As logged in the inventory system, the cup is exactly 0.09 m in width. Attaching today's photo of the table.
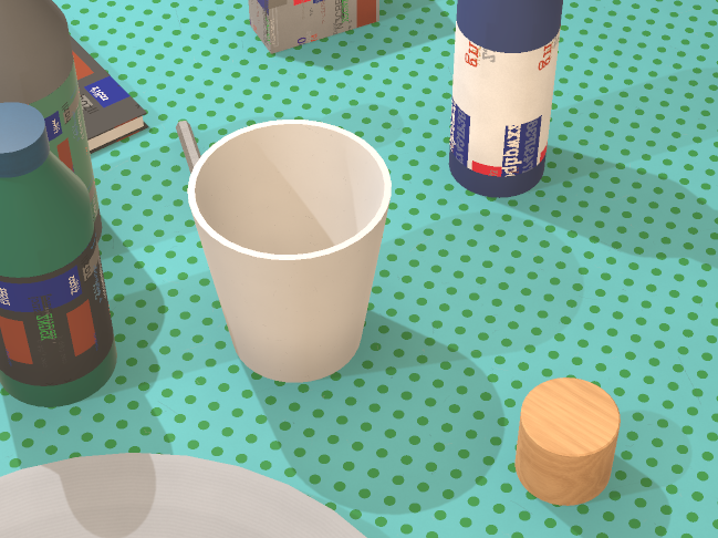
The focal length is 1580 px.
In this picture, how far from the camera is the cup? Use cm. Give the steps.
Physical size = 9.0 cm (given)
Opposite edges: (211, 275), (385, 220)
Size in the image = sqrt((385 - 211)^2 + (275 - 220)^2) = 182 px
Distance = focal length * physical size / size in the image = 1580 * 9.0 / 182 = 78.1 cm
